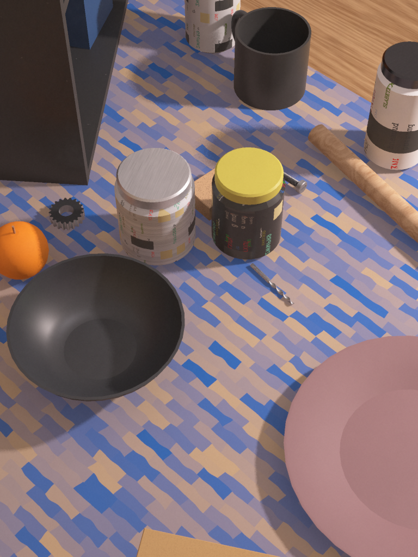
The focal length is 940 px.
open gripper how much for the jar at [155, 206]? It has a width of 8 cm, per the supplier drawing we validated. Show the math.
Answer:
Real size ≈ 8.0 cm (from the question)
Answer: 8.0 cm
